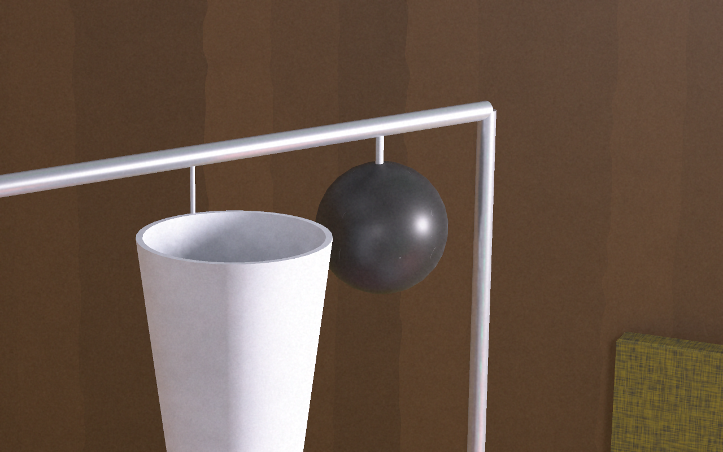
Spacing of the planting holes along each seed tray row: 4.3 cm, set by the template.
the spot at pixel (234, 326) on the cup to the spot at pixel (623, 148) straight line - 266.3 cm
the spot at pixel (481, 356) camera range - 104.3 cm
